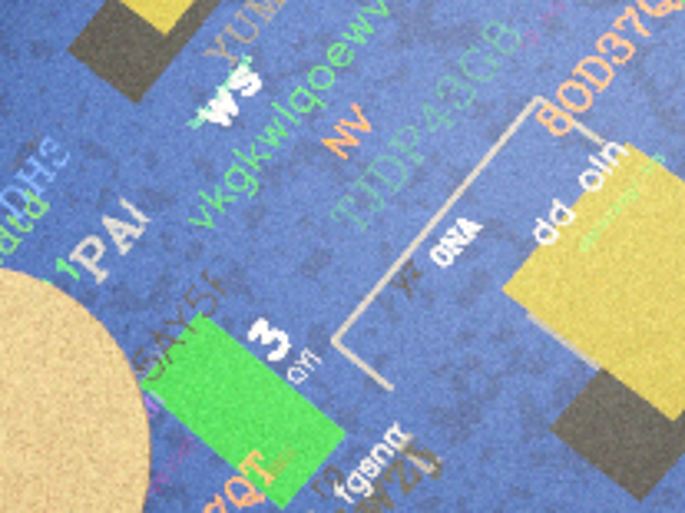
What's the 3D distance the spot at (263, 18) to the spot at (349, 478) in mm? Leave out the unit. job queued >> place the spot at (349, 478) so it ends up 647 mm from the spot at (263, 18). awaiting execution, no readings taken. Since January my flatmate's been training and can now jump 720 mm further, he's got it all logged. 126
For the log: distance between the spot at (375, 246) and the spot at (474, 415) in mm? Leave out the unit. 50
